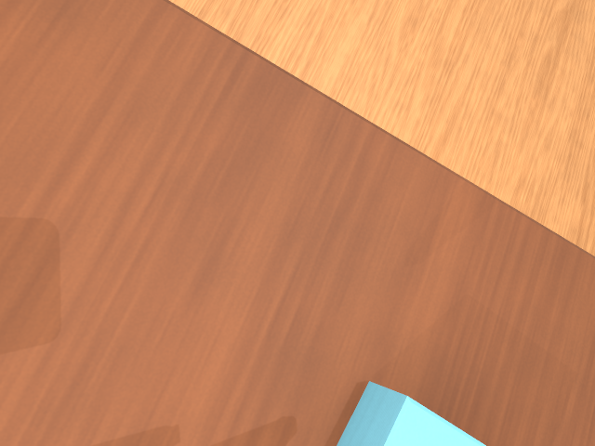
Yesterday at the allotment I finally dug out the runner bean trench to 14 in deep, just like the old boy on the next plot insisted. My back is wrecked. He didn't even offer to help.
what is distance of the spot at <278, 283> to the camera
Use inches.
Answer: 5.2 in.
